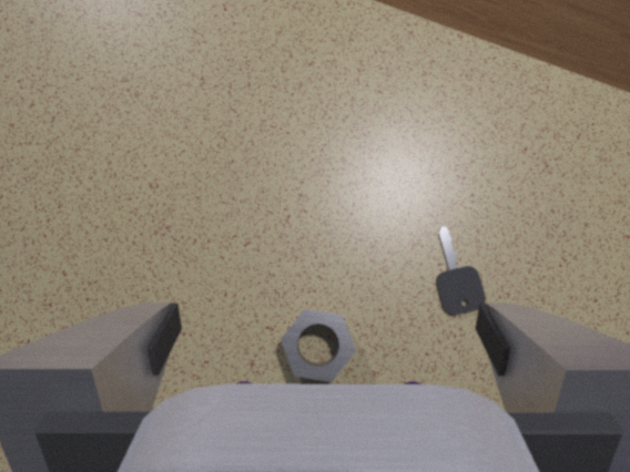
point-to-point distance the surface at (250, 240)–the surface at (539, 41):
1340 millimetres
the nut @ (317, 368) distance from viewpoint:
259 millimetres
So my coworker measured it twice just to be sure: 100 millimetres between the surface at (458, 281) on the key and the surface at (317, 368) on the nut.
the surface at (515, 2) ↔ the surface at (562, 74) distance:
1176 millimetres
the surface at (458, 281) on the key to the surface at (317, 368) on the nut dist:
100 millimetres
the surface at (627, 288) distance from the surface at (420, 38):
208 millimetres
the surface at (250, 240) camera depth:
280 millimetres
